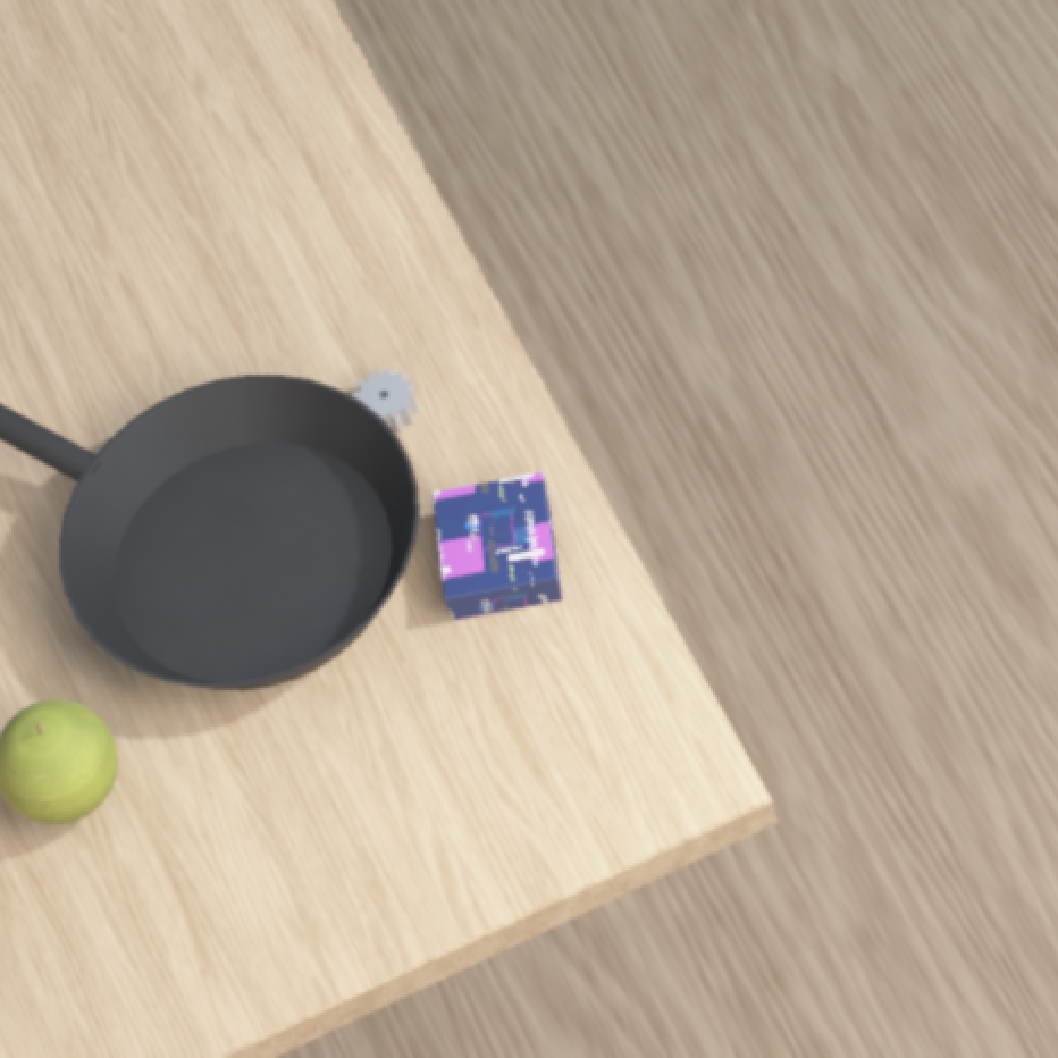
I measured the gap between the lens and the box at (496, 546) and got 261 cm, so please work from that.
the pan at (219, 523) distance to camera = 268 cm
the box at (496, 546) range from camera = 261 cm
